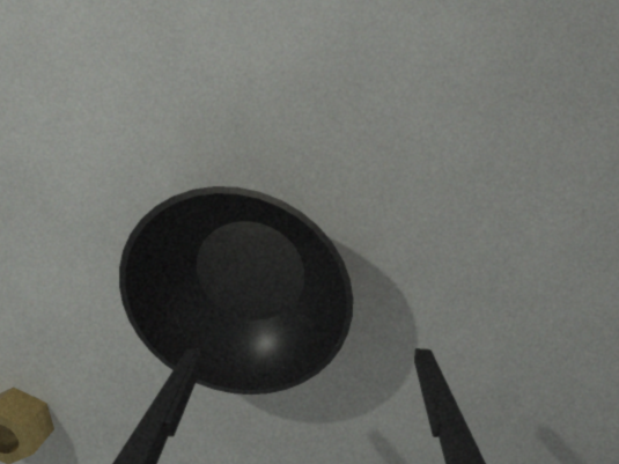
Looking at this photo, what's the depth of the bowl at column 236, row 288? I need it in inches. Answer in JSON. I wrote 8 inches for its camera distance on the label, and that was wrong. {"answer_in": 9}
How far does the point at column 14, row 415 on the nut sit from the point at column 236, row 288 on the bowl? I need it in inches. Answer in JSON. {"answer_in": 6}
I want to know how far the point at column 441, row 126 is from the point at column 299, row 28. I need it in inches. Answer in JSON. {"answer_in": 3}
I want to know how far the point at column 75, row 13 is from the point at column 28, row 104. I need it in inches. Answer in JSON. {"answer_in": 2}
